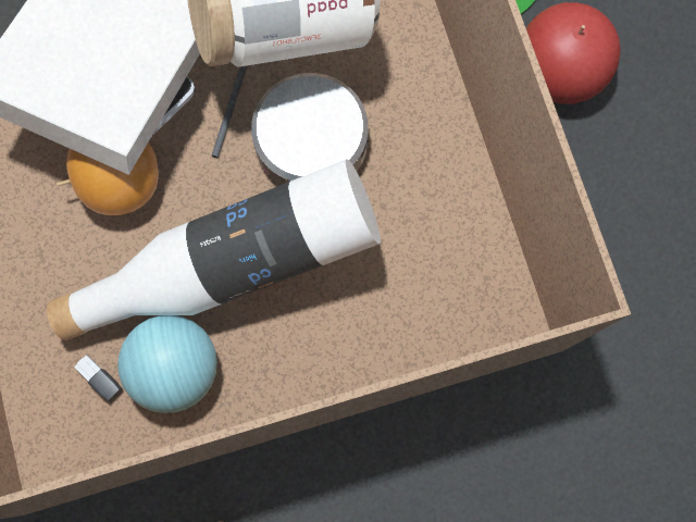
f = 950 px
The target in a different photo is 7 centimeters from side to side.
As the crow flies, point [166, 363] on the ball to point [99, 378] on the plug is 7.9 centimeters.
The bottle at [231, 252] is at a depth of 61.2 centimeters.
